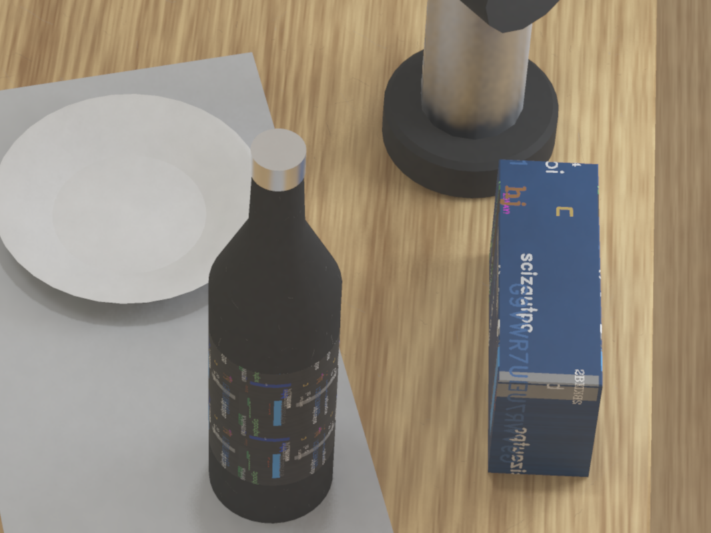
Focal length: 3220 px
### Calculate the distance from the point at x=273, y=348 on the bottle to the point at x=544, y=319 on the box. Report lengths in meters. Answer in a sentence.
Taking depth into account, the point at x=273, y=348 on the bottle and the point at x=544, y=319 on the box are 0.2 meters apart.

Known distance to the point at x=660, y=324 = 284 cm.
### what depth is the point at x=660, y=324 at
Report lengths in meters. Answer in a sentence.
The distance from the camera to the point at x=660, y=324 is 2.84 meters.

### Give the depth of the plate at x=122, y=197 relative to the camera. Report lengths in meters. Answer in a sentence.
Seen from the camera, the plate at x=122, y=197 lies at a depth of 2.09 meters.

